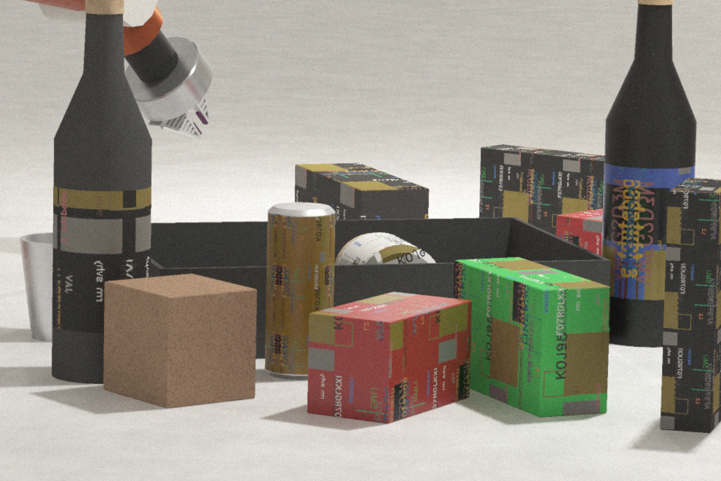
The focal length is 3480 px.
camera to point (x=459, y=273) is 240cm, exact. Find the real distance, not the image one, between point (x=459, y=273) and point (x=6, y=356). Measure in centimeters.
33cm
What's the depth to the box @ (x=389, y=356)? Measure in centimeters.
226cm
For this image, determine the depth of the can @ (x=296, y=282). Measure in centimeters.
240cm
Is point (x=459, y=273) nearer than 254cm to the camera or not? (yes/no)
yes
